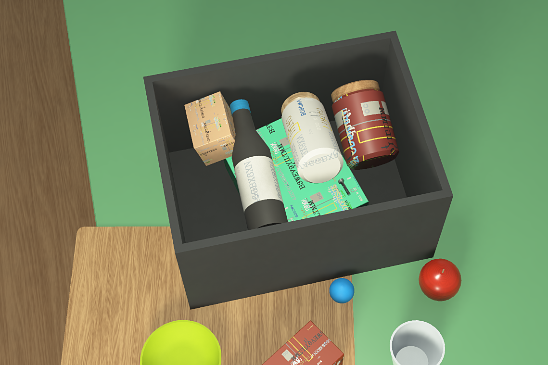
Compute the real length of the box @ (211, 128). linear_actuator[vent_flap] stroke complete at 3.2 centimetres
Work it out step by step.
Depth ≈ 146.3 cm
Endpoints: (203, 98), (220, 160)
Size in the image = √((220 - 203)² + (160 - 98)²) = 64 px
Focal length ≈ 940 px
Physical size = depth · size in the image / focal length = 146.3 · 64 / 940 = 10.0 cm
